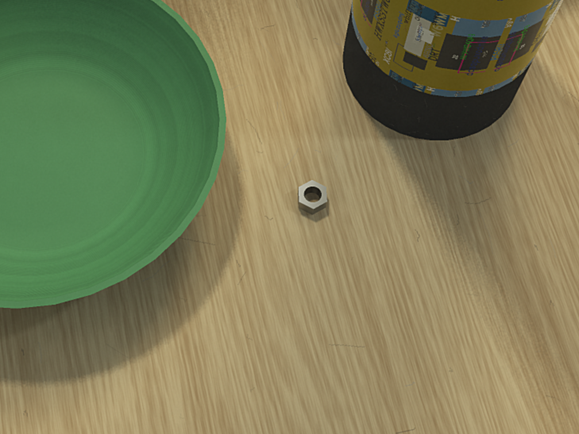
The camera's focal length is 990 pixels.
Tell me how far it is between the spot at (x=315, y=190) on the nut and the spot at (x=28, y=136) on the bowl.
13.7 cm

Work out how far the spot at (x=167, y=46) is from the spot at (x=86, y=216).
8.9 cm

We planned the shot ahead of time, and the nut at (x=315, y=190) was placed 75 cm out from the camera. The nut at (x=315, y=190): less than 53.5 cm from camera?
no

